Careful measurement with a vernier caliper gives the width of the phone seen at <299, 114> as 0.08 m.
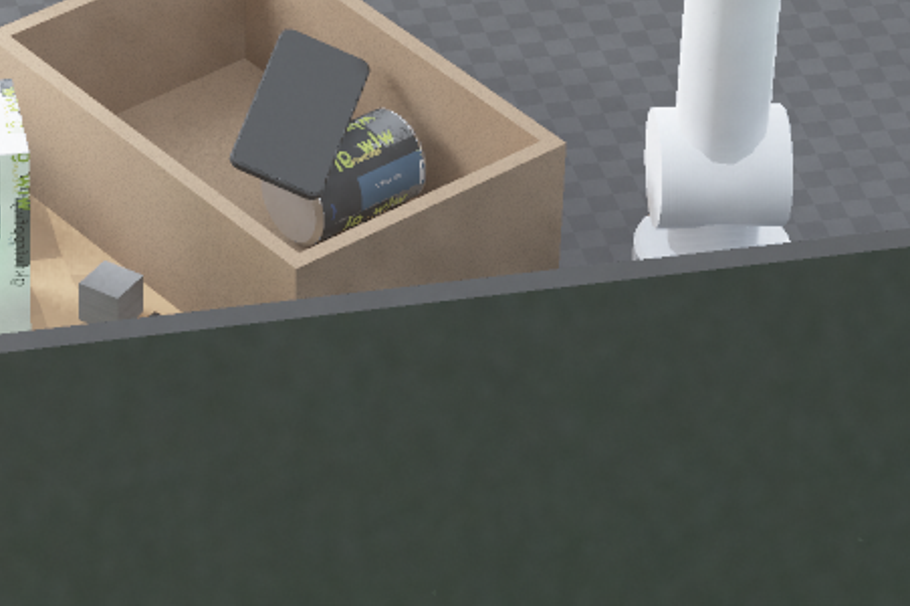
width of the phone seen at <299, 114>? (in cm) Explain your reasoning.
Real size = 8.0 cm (from the question)
So the width is 8.0 cm.
